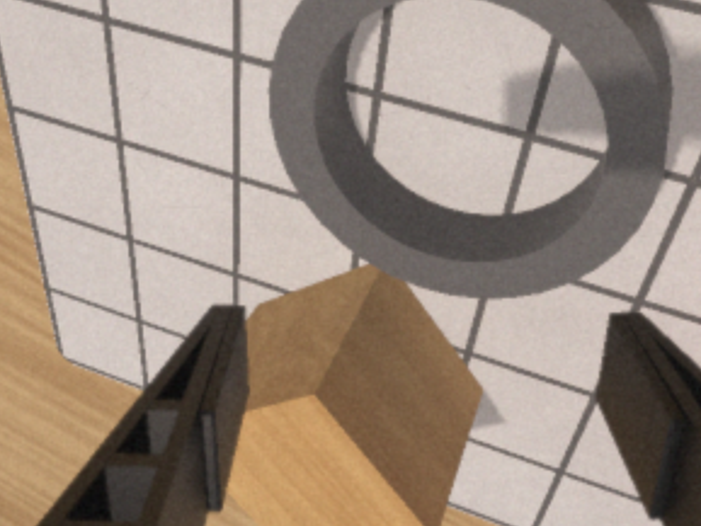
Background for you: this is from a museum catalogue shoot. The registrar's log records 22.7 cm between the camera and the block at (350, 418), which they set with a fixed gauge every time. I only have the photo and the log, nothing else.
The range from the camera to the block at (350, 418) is 22.7 cm.
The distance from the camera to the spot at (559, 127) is 21.3 cm.
